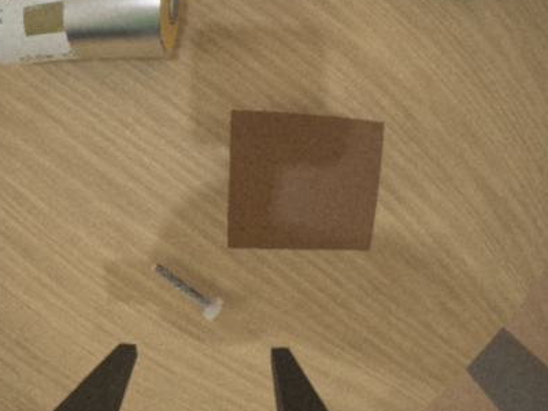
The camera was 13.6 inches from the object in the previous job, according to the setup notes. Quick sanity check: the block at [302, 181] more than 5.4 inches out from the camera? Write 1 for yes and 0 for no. 0
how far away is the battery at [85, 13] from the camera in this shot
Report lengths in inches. about 2.9 inches
